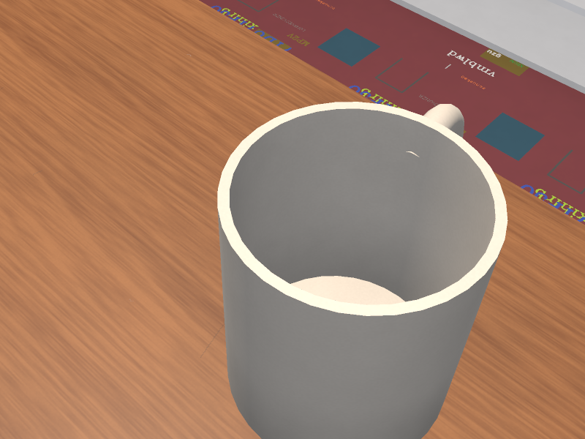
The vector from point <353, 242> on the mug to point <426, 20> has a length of 1331 mm.
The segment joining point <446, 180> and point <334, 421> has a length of 75 mm.
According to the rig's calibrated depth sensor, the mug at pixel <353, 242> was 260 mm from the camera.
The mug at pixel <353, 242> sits 260 mm from the camera.
